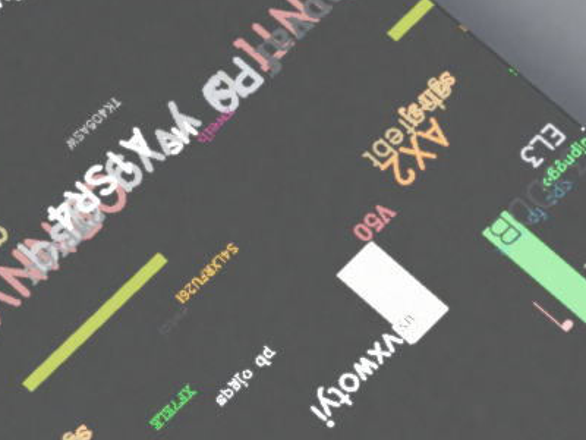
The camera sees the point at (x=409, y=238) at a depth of 53.7 cm.
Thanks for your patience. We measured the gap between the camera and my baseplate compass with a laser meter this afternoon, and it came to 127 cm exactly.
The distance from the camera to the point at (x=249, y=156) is 54 cm.
